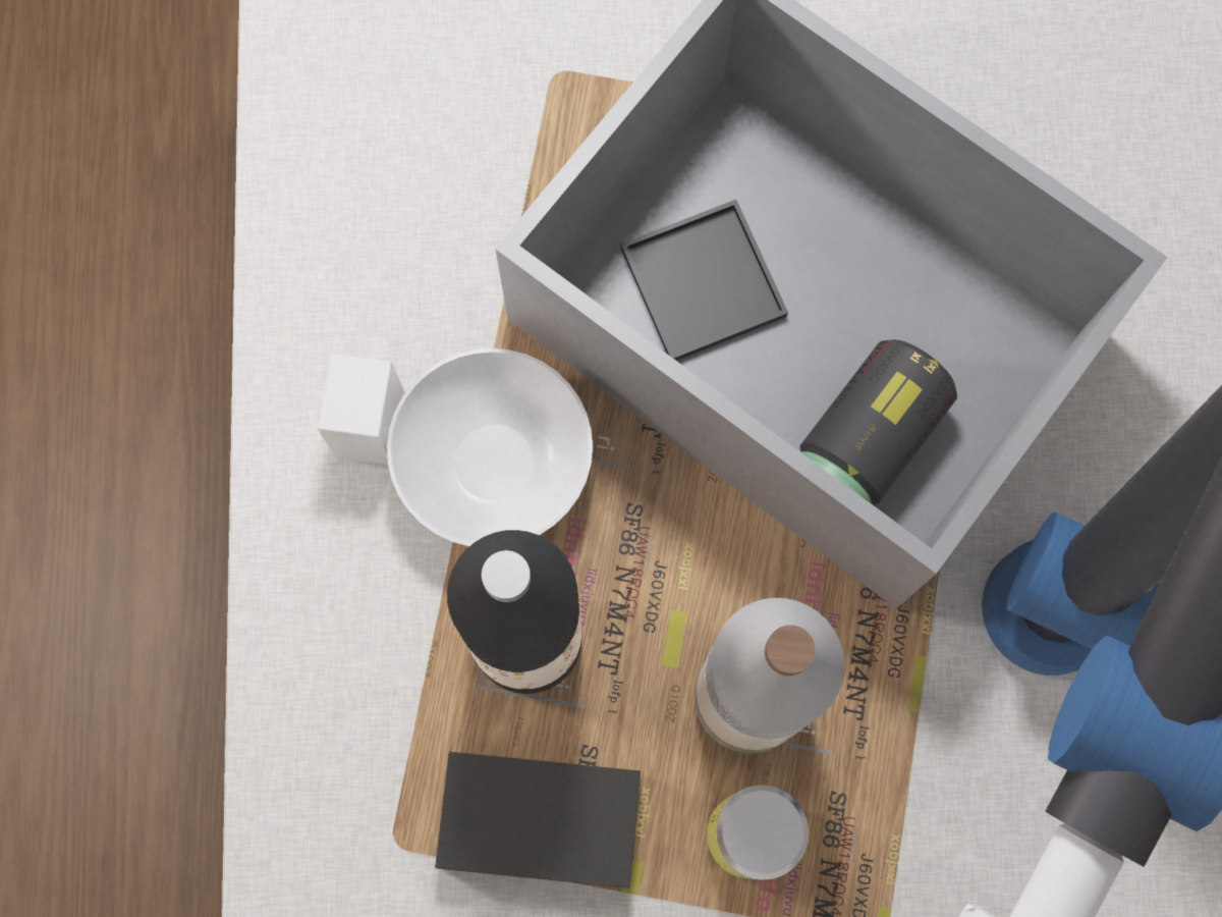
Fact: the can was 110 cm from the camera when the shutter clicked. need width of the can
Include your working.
Distance from the camera ~ 110.0 cm (from the question)
Edges: (707, 832), (808, 832)
Apparent size = 808 - 707 = 101 px
Focal length ~ 1700 px
Real size = distance from the camera * apparent size / focal length = 110.0 * 101 / 1700 = 6.5 cm
